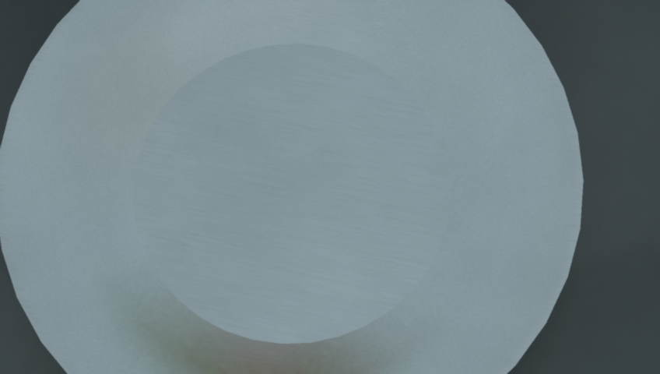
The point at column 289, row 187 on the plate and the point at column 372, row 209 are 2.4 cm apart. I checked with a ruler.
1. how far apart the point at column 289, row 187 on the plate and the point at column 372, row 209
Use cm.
2.4
